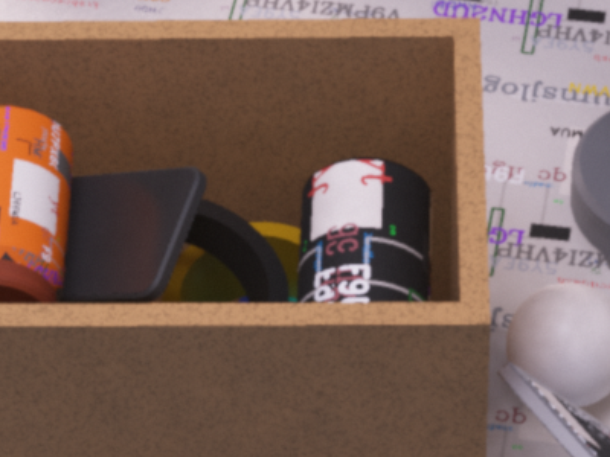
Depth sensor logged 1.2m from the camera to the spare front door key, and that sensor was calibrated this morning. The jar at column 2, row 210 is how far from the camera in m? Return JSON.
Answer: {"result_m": 1.36}
